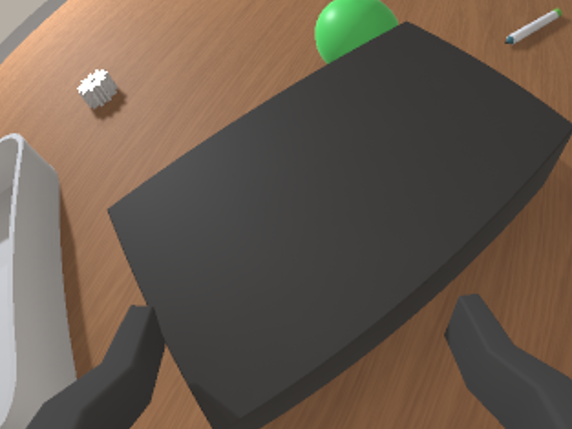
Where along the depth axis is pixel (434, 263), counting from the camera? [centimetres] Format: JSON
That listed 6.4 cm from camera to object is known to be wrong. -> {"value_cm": 11.6}
